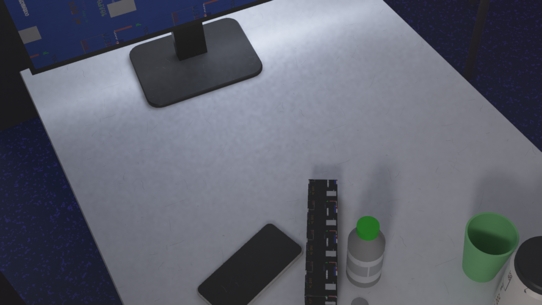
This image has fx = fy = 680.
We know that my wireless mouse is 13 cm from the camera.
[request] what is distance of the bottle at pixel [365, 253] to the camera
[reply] ~89.6 cm
